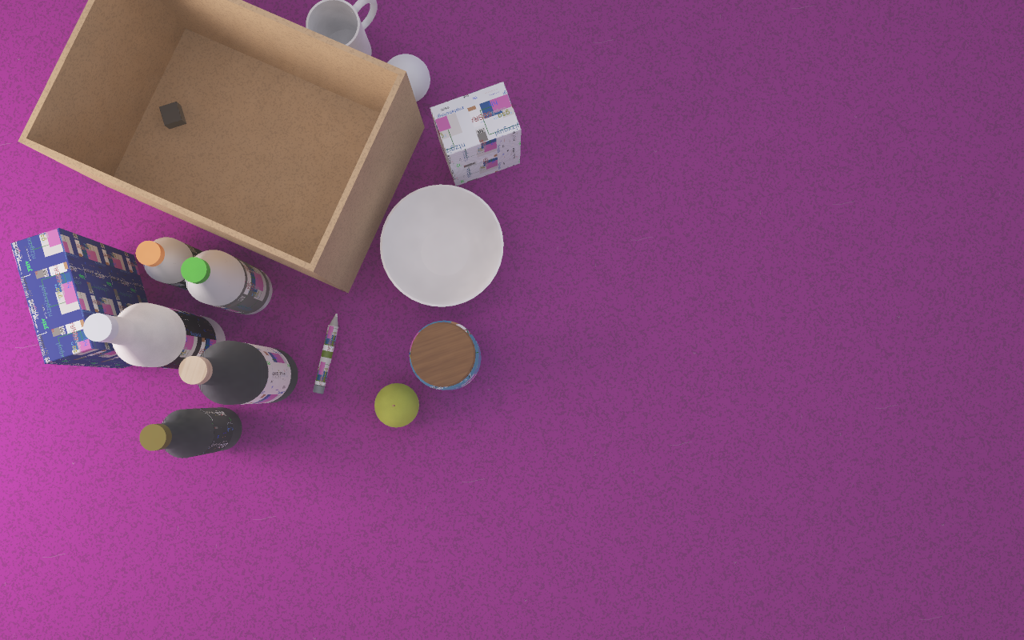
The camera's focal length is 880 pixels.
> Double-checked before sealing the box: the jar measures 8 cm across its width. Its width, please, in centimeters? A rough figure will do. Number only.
8
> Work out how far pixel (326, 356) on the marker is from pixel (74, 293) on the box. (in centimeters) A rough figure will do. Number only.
29
